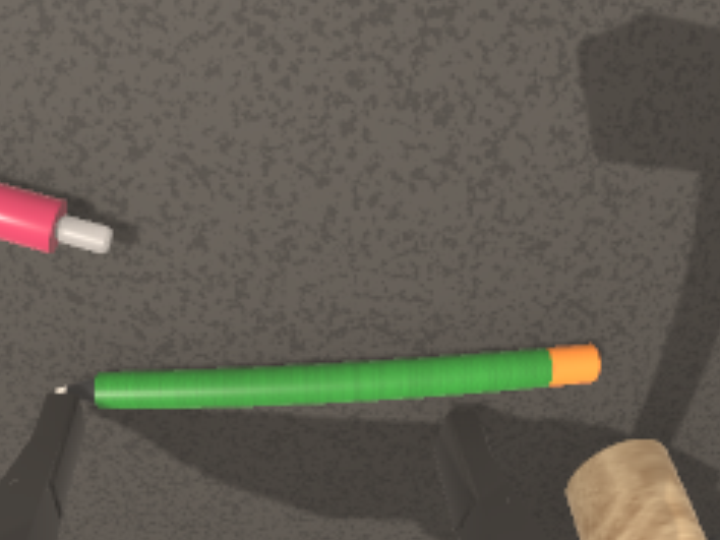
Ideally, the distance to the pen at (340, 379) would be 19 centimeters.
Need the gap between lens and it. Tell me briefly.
Somewhere near 13.2 centimeters.
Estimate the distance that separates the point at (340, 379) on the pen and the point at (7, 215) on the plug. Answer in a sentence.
The distance is about 7.8 centimeters.
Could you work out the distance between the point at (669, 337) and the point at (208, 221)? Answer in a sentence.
The distance is about 11.8 centimeters.
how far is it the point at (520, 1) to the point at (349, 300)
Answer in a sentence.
I'd say 7 centimeters.
